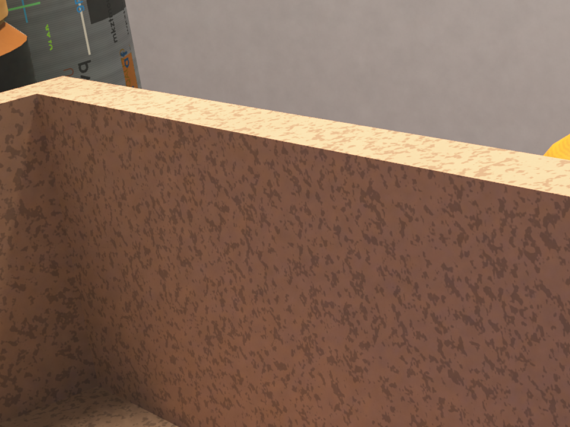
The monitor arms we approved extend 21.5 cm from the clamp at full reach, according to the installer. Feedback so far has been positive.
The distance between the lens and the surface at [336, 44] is 385.2 cm.
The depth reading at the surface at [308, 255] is 28.6 cm.
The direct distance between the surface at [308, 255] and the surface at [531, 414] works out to 5.8 cm.
